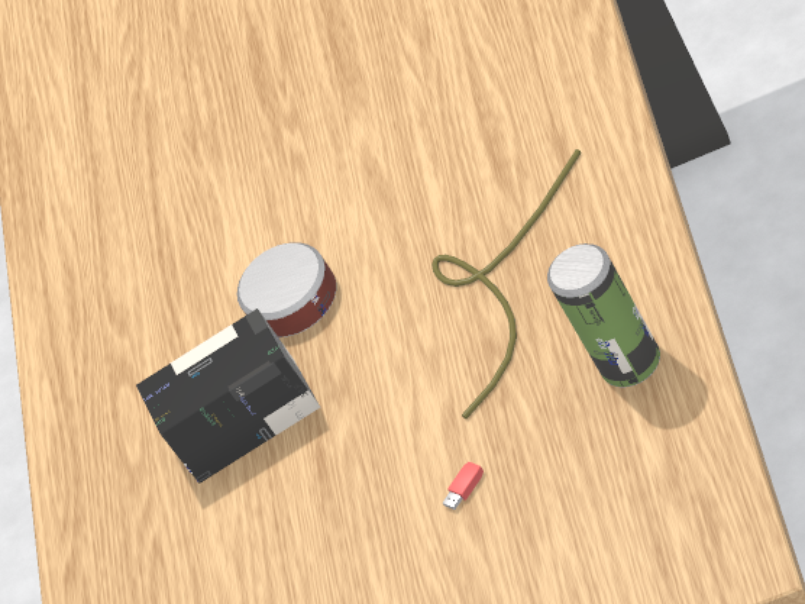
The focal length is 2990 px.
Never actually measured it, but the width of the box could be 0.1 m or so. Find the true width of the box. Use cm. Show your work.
Distance ≈ 253.3 cm
Edges: (164, 436), (290, 357)
Apparent size = √((290 - 164)² + (436 - 357)²) = 149 px
Actual size = distance × apparent size / focal length = 253.3 × 149 / 2990 = 12.6 cm
